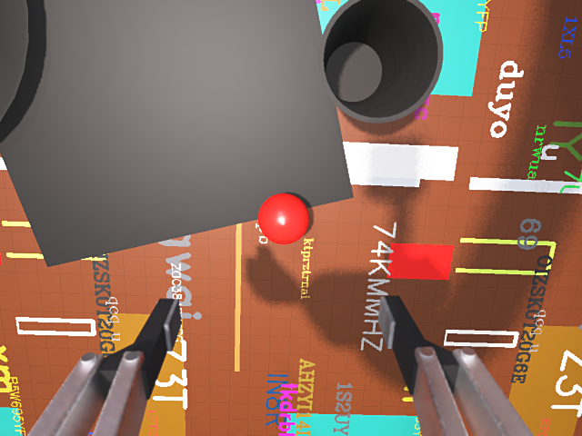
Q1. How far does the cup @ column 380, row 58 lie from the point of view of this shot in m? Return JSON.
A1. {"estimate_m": 0.297}

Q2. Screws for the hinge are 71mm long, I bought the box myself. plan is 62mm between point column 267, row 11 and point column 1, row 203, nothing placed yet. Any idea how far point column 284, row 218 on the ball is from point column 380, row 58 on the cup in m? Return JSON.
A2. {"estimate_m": 0.138}

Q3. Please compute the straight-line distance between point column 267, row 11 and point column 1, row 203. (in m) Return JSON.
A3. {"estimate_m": 0.259}

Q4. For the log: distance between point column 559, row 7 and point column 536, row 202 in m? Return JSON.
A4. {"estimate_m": 0.147}

